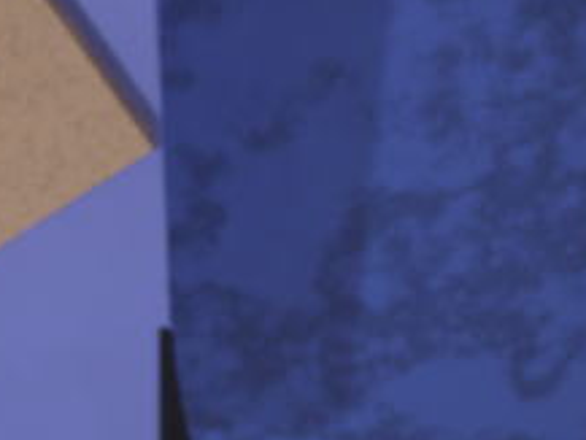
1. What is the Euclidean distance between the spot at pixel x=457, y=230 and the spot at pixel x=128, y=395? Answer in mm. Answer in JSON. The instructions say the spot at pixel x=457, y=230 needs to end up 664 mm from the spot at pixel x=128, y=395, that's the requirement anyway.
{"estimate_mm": 827}
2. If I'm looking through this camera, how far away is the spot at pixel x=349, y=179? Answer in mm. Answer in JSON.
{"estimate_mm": 1152}
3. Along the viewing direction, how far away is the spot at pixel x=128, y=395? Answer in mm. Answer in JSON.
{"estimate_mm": 493}
